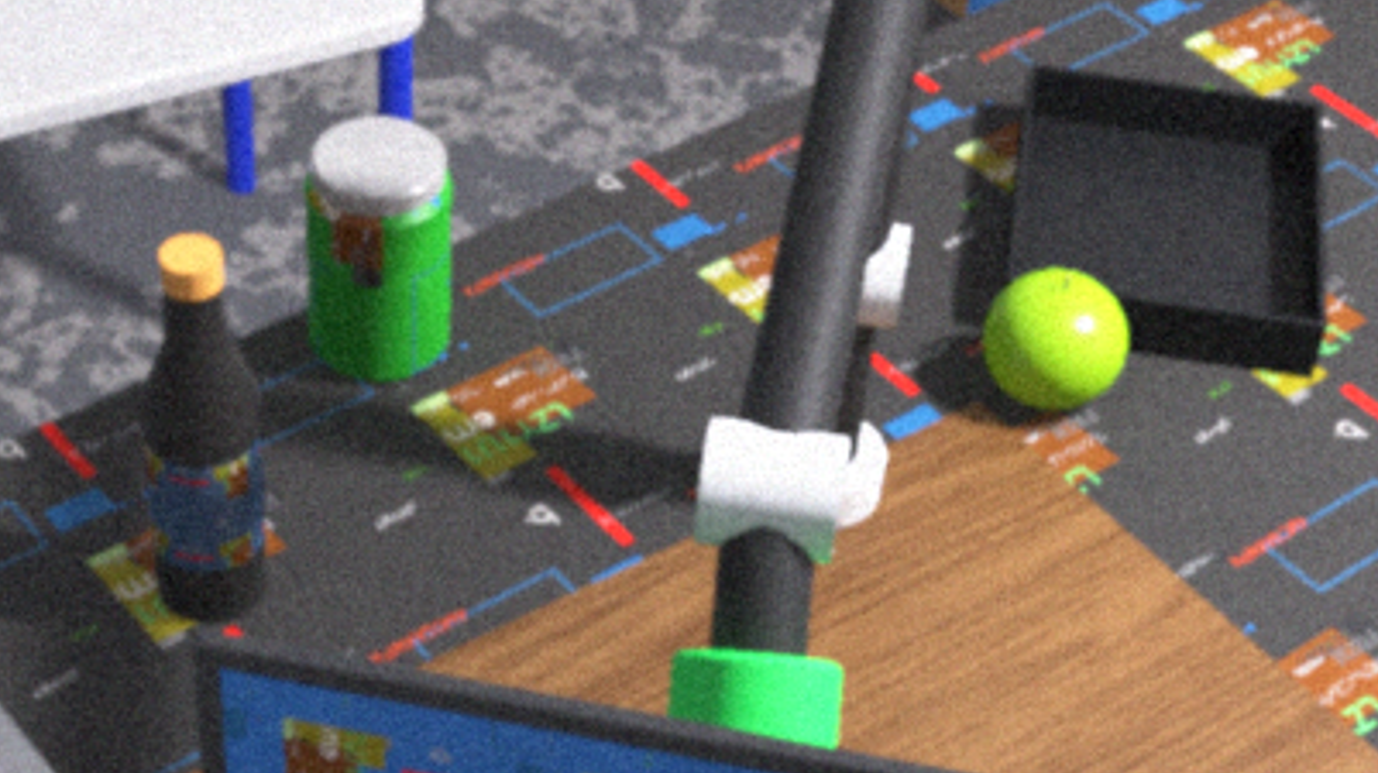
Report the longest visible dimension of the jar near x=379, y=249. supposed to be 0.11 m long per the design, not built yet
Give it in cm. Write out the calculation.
Distance ≈ 161.8 cm
Opposite edges: (378, 118), (378, 379)
Size in the image = 379 - 118 = 261 px
Focal length ≈ 2820 px
True size = distance * size in the image / focal length = 161.8 * 261 / 2820 = 15.0 cm
